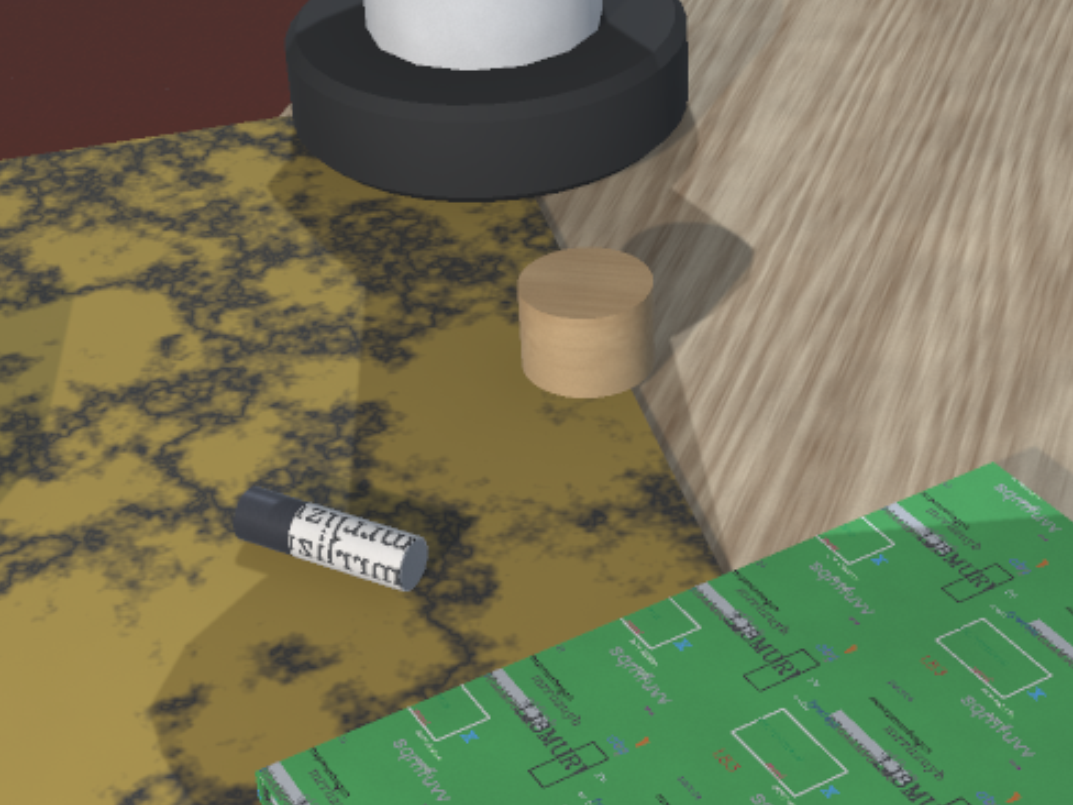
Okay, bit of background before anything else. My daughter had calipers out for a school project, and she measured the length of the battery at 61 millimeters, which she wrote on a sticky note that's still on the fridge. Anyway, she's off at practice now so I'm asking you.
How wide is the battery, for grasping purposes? 16 millimeters wide.
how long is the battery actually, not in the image According to the information above, 61 millimeters.
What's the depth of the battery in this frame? That's 681 millimeters.
